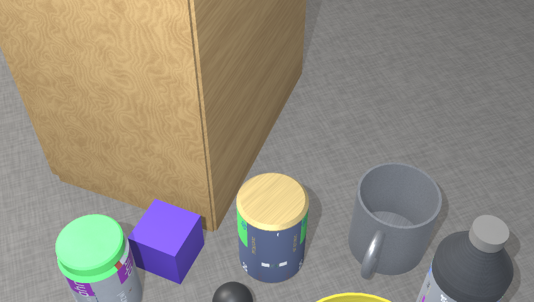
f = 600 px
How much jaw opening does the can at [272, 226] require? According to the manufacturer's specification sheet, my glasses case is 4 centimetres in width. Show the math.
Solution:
Depth: about 61.0 cm
Edges: (237, 227), (306, 227)
Apparent size = 306 - 237 = 69 px
Physical size = depth * apparent size / focal length = 61.0 * 69 / 600 = 7.0 cm
